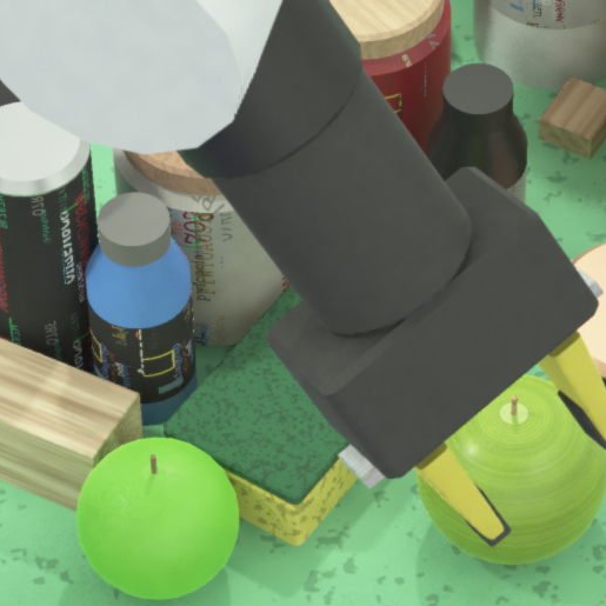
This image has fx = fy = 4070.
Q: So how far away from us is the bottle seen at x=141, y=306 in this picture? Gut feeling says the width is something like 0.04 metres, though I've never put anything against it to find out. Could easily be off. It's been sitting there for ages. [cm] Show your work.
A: Actual size ≈ 4.4 cm
Endpoints: (88, 313), (192, 305)
Size in pixels = √((192 - 88)² + (313 - 305)²) = 104 px
Distance = focal length × actual size / size in pixels = 4070 × 4.4 / 104 = 172.2 cm
